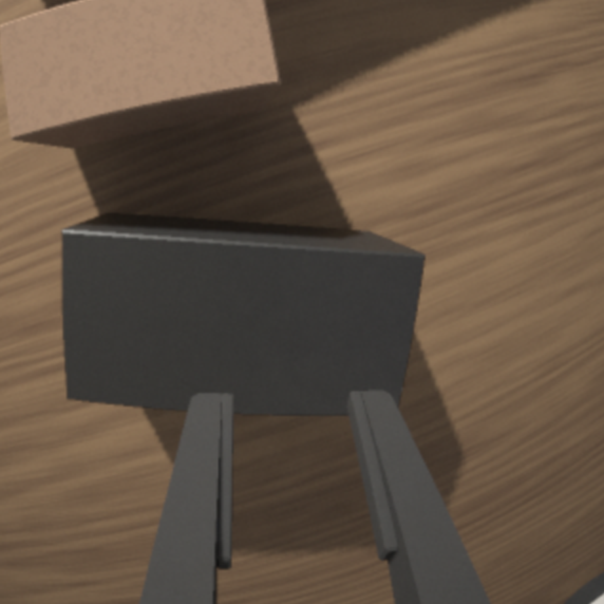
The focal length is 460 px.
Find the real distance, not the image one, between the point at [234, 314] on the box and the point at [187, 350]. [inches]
about 0.7 in

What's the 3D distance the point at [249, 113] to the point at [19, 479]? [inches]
about 8.8 in

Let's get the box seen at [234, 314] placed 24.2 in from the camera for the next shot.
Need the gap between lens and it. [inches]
about 5.3 in

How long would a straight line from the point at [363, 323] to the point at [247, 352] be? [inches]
about 1.5 in

